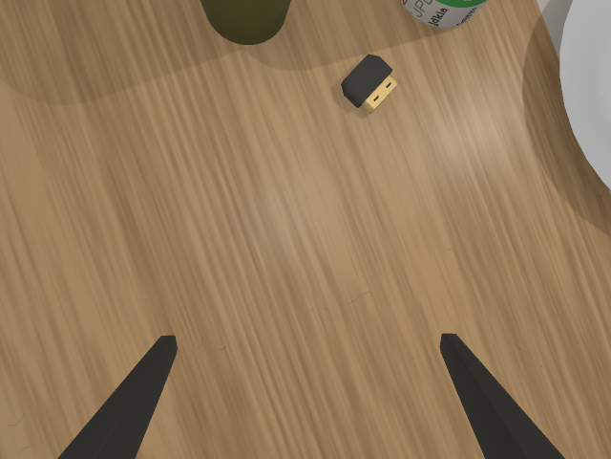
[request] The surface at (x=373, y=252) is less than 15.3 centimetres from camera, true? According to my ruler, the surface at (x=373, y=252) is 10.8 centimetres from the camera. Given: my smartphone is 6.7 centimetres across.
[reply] Yep
